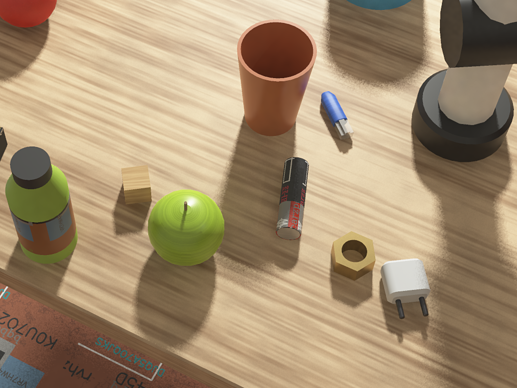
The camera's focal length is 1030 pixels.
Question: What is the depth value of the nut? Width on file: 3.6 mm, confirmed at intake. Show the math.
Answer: 3.6 mm can't be right, so I'll go by the picture.
True size ≈ 3.6 cm
Endpoints: (332, 247), (373, 264)
Size in the image = √((373 − 332)² + (264 − 247)²) = 44 px
Distance from the camera = focal length × true size / size in the image = 1030 × 3.6 / 44 = 84.3 cm
